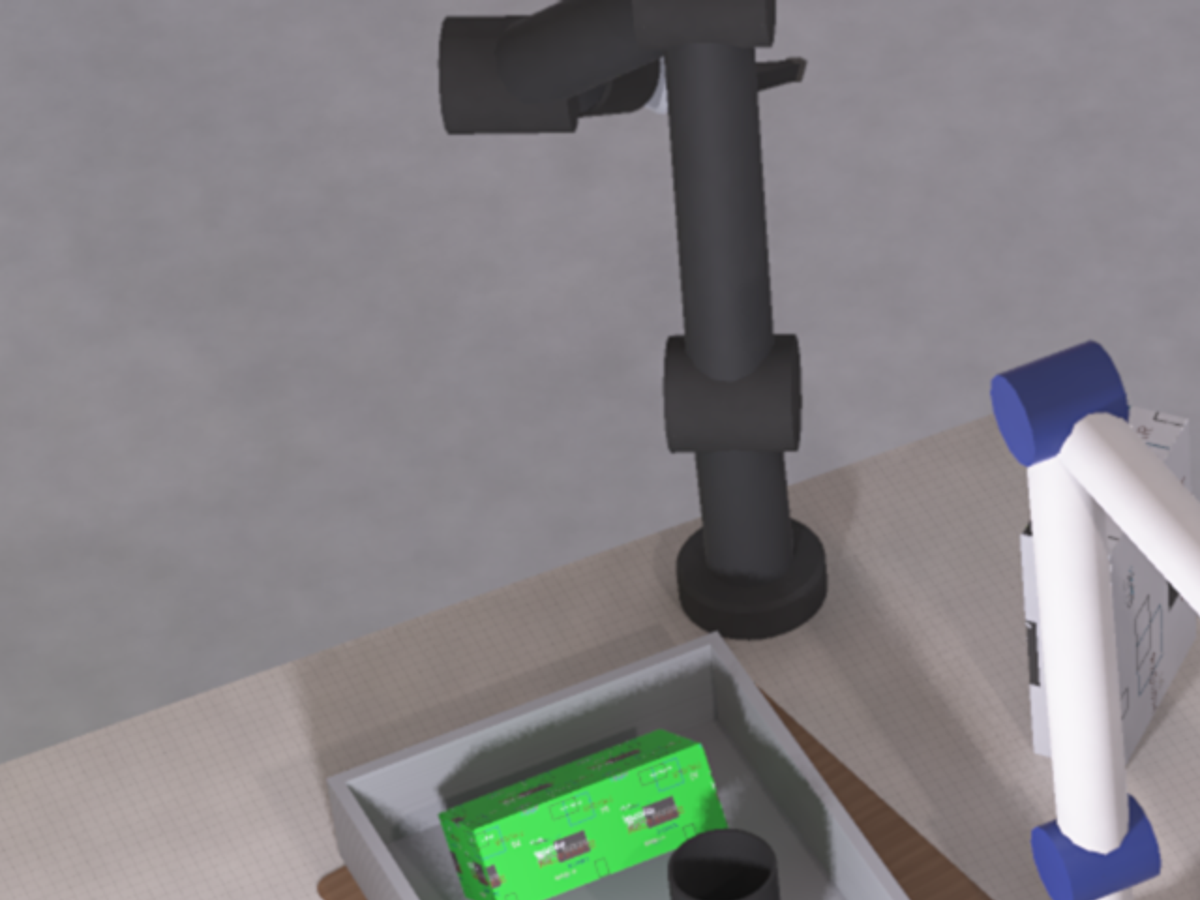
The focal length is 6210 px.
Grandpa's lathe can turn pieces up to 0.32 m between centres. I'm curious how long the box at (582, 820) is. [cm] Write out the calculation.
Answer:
Depth ≈ 427.0 cm
Endpoints: (456, 869), (709, 773)
Span in the image = sqrt((709 - 456)^2 + (869 - 773)^2) = 271 px
Actual span = depth * span in the image / focal length = 427.0 * 271 / 6210 = 18.6 cm
